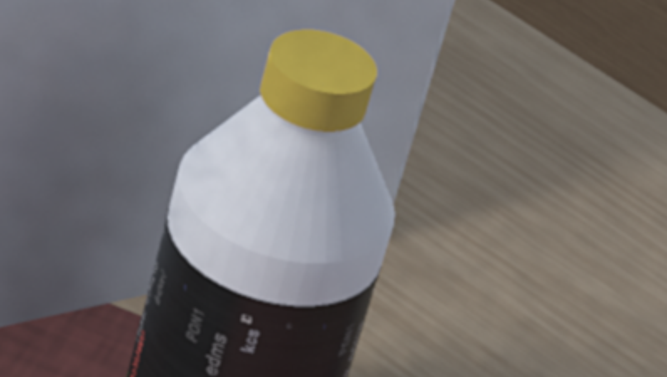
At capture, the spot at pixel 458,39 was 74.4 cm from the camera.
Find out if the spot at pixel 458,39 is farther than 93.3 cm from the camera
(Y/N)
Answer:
N
